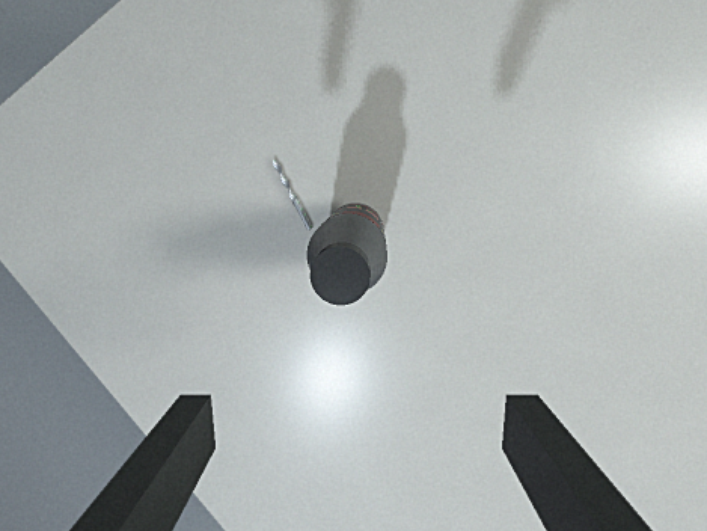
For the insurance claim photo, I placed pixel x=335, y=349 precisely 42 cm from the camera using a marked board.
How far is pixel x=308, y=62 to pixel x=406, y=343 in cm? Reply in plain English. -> Going straight from pixel x=308, y=62 to pixel x=406, y=343 covers 30 centimetres.
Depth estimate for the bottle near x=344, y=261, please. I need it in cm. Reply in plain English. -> The bottle near x=344, y=261 is at a depth of 21.5 centimetres.
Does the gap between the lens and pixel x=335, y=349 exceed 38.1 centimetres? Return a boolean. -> true
